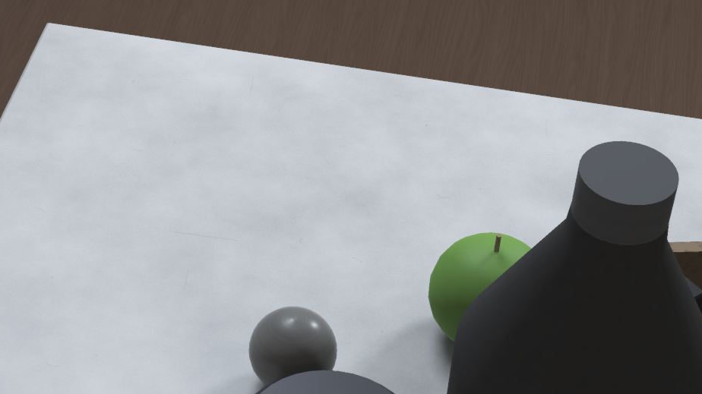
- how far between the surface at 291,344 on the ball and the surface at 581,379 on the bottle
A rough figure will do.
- 32 centimeters
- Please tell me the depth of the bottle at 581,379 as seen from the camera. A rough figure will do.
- 58 centimeters
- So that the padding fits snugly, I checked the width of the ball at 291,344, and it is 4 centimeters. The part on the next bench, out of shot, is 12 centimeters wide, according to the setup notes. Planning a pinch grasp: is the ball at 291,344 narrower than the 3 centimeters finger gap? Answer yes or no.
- No
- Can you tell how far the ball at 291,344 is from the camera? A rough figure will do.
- 87 centimeters
